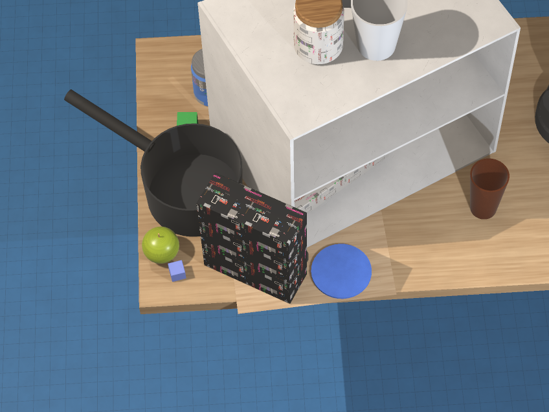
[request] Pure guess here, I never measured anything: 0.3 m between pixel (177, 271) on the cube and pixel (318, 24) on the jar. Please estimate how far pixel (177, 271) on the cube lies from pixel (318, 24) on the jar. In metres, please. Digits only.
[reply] 0.53
